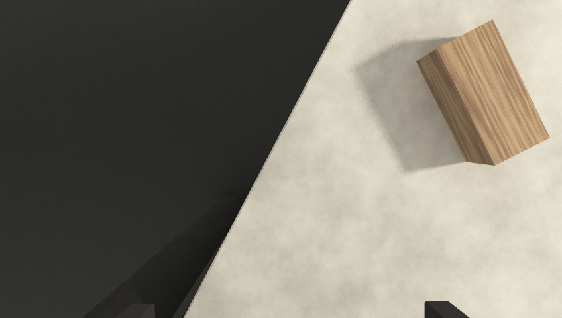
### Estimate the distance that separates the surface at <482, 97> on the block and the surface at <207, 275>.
around 332 millimetres

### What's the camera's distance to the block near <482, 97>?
around 304 millimetres

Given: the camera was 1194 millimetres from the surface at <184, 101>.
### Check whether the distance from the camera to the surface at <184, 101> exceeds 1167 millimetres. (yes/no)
yes

